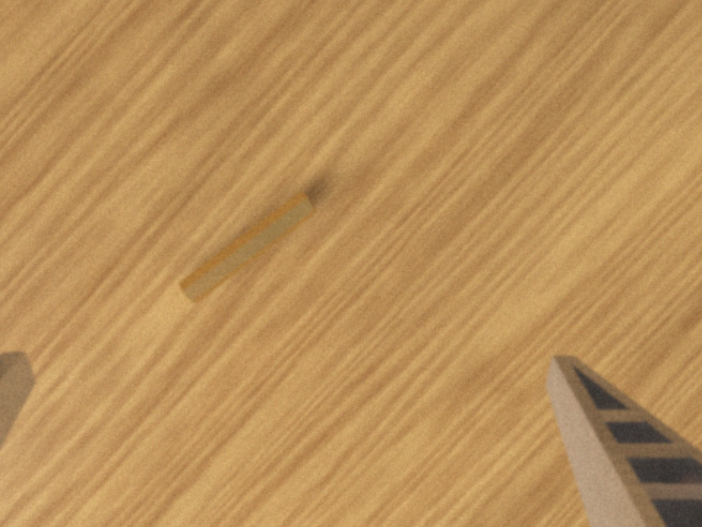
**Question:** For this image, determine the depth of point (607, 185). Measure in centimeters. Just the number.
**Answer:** 19.2

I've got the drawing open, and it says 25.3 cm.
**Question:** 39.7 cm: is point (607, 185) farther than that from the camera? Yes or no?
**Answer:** no

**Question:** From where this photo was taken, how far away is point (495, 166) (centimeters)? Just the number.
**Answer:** 24.3

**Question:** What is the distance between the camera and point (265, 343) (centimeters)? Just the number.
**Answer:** 24.8

